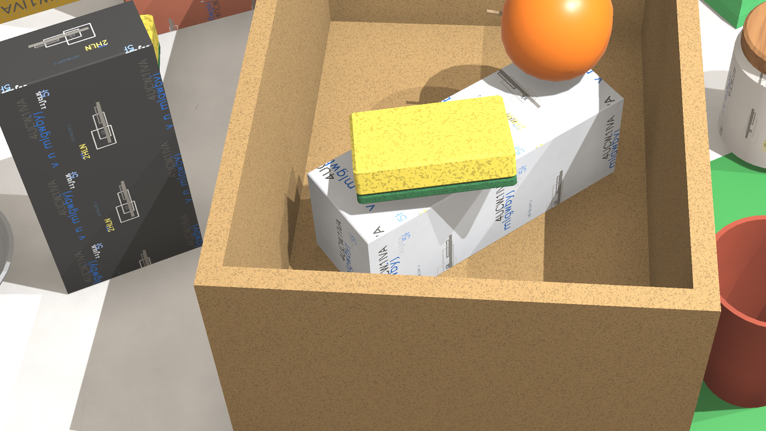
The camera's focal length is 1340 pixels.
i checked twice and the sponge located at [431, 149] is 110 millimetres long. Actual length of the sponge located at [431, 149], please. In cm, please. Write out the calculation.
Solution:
True size: about 11.0 cm (given)
So the length is 11.0 cm.
